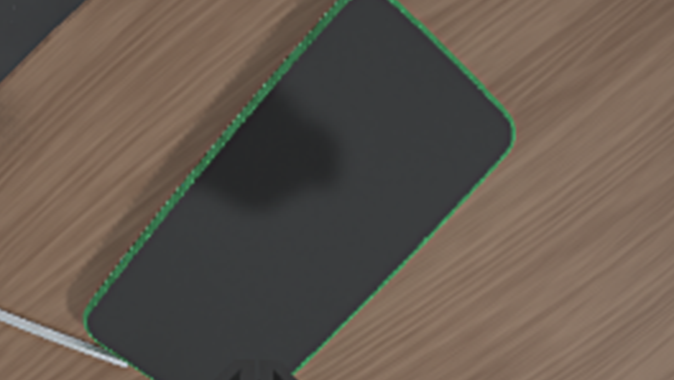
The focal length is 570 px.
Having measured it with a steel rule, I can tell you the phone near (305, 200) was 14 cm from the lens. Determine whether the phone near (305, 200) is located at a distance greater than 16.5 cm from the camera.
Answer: no
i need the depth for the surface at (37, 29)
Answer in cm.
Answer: 77.3 cm
